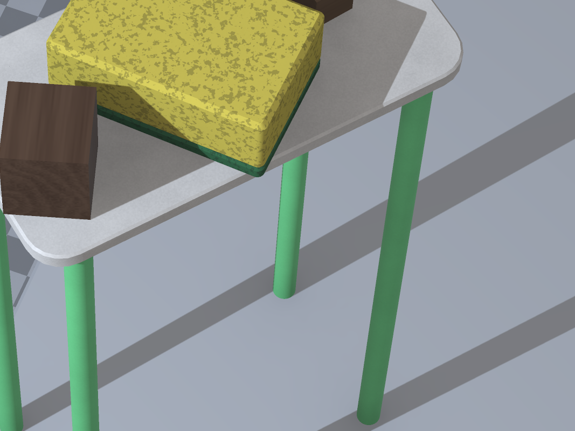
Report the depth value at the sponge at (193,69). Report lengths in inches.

Approximately 39 inches.

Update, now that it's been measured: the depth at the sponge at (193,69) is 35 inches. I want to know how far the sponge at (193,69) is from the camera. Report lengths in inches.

35 inches.

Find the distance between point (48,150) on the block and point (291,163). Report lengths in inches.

Approximately 9 inches.

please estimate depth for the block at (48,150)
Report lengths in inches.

Approximately 34 inches.

